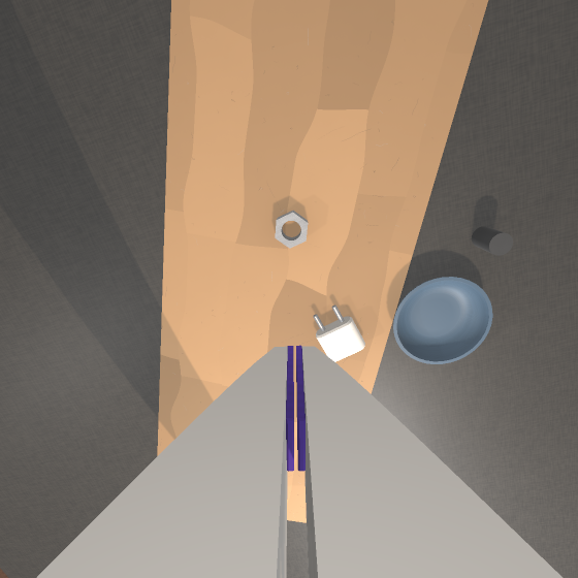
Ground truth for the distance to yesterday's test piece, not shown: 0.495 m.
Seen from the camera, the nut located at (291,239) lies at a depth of 0.279 m.
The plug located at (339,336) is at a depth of 0.302 m.
